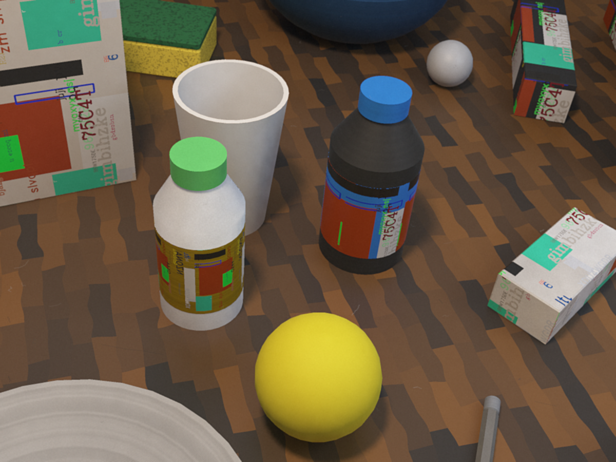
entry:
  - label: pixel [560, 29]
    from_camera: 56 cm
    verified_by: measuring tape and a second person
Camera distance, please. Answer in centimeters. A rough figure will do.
The stated value is 56 cm.
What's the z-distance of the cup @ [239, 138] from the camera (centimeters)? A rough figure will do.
It's 37 cm away.
